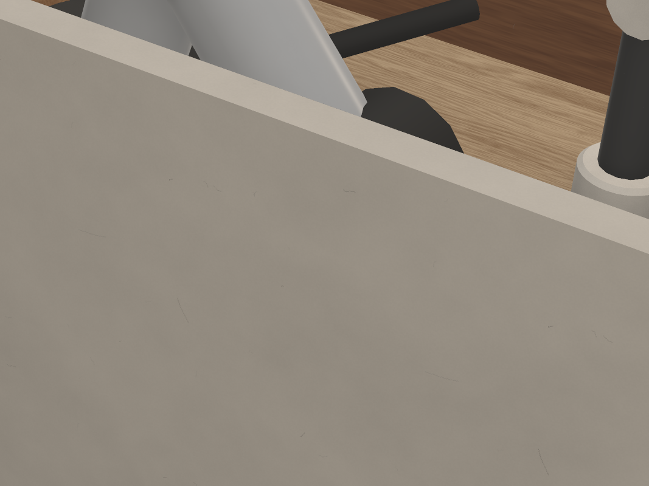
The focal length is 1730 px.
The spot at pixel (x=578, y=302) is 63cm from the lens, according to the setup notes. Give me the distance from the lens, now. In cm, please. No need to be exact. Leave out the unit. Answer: 63
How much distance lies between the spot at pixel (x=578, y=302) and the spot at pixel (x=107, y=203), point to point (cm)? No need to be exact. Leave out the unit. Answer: 21
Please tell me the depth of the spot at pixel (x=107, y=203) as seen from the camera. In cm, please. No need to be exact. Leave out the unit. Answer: 73
